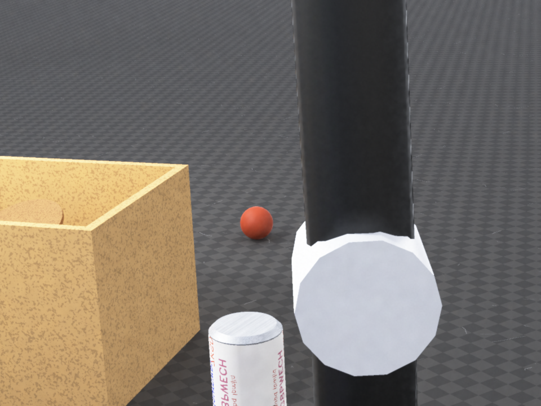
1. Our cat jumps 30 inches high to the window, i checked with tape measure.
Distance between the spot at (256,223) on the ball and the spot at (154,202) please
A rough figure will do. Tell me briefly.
About 14 inches, straight-line.
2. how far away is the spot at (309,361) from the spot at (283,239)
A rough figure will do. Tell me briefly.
Around 14 inches.
